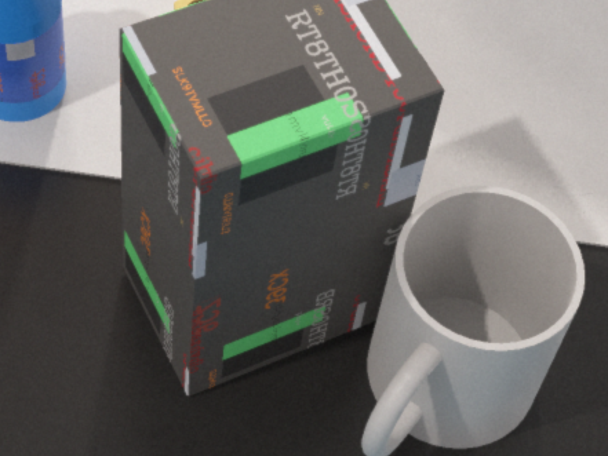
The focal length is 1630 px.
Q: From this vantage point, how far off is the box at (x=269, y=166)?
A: 55.2 cm
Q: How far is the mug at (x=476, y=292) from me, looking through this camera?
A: 70.6 cm
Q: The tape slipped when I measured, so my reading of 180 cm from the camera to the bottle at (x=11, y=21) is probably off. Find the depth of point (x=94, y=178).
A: 73.4 cm
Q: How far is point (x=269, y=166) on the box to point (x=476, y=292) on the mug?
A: 18.3 cm
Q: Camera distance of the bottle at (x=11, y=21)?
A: 68.5 cm
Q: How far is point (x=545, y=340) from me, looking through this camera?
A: 60.9 cm
